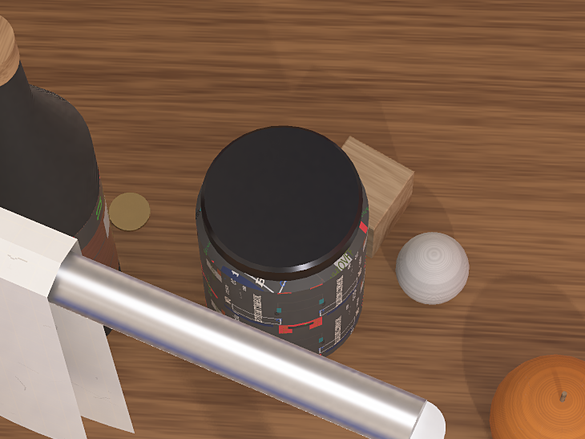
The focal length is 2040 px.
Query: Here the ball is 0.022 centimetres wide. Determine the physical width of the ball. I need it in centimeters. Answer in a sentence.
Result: 0.022 centimetres can't be right. It looks like about 3.9 centimetres.
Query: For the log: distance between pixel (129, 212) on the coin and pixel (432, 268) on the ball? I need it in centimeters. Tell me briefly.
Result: Just about 18 centimetres.
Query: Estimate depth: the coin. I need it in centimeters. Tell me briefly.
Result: Close to 117.8 centimetres.
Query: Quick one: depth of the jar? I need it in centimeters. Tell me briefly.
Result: About 101.3 centimetres from the camera.
